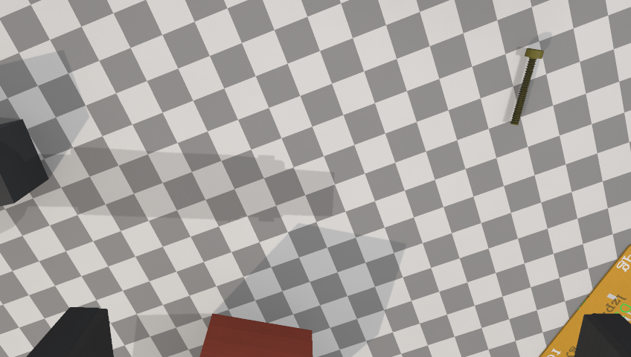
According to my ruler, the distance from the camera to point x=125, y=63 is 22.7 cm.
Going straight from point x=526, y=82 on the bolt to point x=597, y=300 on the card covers 13.5 cm.
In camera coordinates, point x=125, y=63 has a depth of 22.7 cm.
